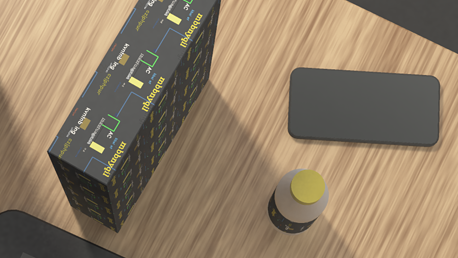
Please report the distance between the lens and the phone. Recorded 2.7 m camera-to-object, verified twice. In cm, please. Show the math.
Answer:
Depth = 270.0 cm (your figure)
No estimate is needed, so the answer is 270.0 cm.
